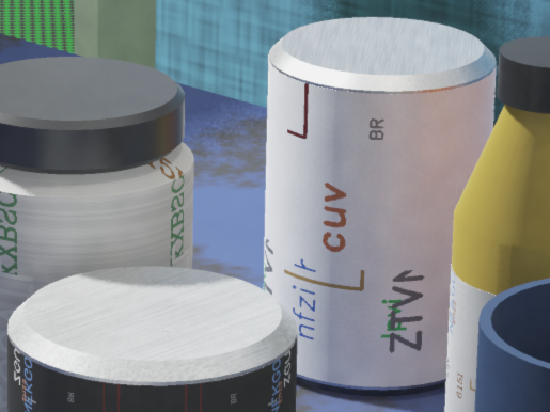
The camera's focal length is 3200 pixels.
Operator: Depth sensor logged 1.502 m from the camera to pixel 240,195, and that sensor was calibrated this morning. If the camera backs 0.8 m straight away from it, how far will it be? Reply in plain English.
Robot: That comes to 2.302 m.
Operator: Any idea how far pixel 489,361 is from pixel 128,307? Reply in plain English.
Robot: Measured in 3D, the distance from pixel 489,361 to pixel 128,307 is 0.113 m.
